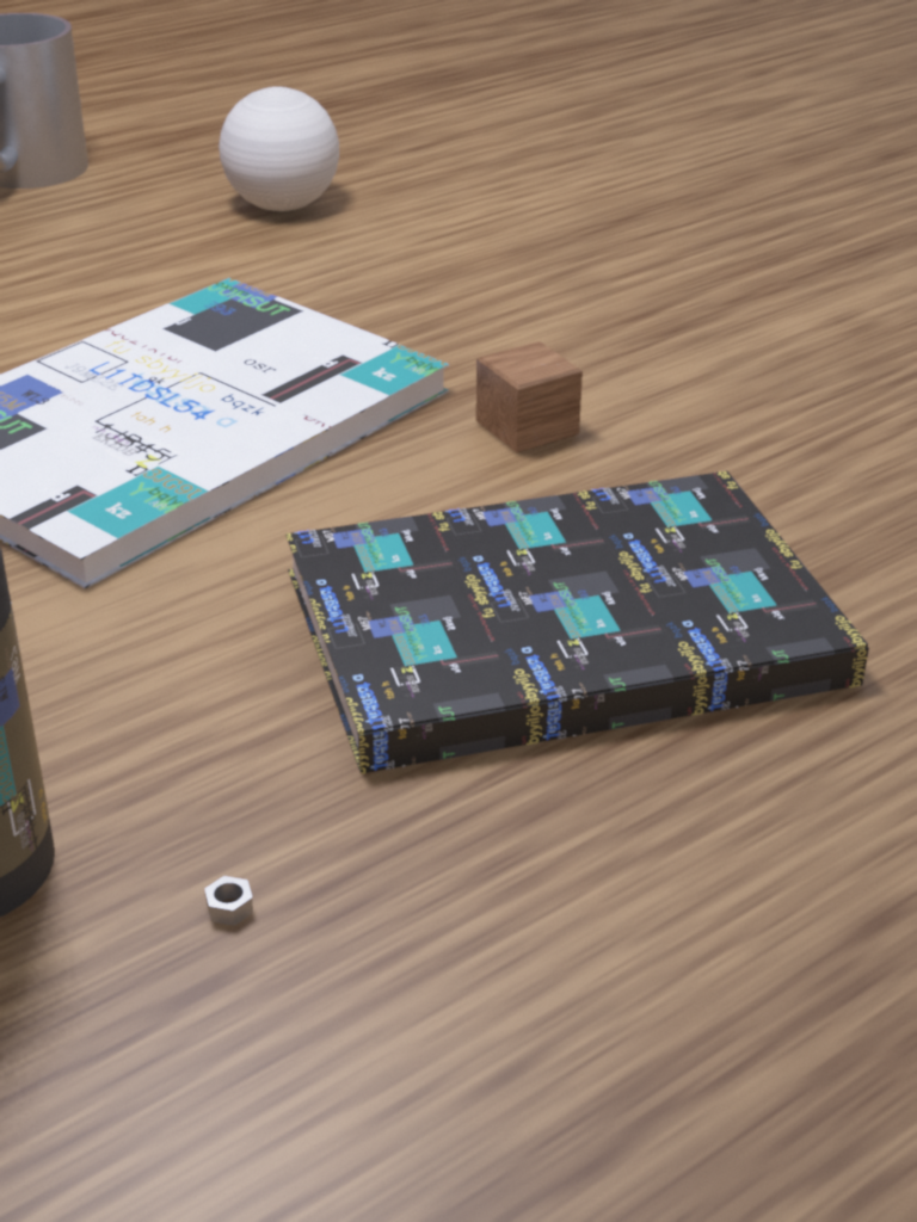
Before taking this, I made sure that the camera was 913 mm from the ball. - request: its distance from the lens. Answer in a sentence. Relative to the camera, the ball sits at a depth of 913 mm.
